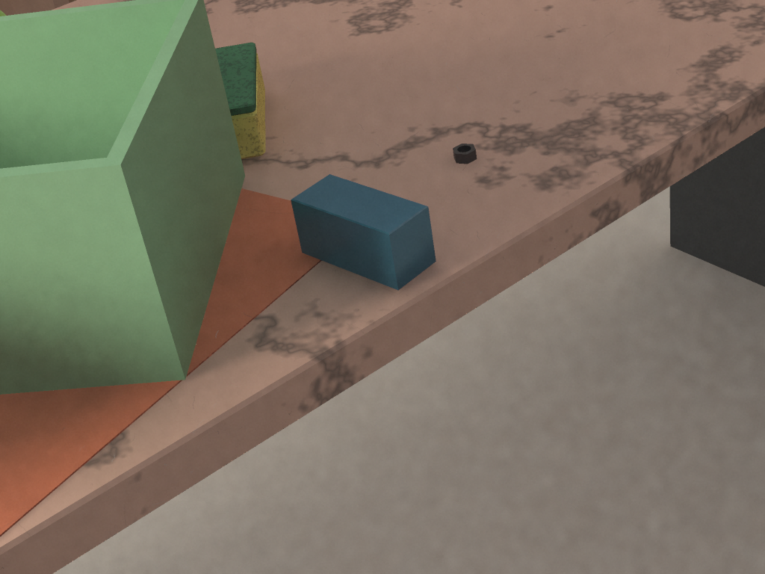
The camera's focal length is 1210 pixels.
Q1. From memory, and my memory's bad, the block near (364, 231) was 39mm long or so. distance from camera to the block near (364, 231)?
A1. Roughly 619mm.

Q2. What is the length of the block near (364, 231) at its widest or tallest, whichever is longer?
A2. Roughly 82mm.

